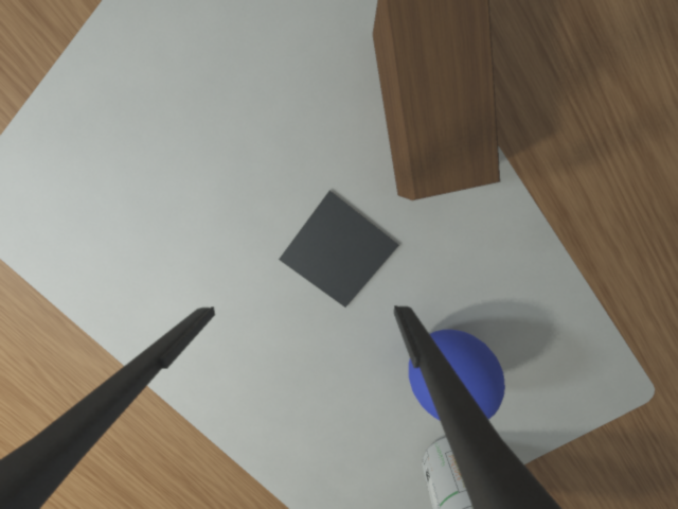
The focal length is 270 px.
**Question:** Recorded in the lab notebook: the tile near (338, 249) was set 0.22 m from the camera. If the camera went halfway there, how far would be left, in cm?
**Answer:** 11

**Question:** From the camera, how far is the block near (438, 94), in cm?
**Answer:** 14.3

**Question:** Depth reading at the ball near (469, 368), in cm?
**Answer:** 18.1

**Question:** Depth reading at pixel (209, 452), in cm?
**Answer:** 28.7

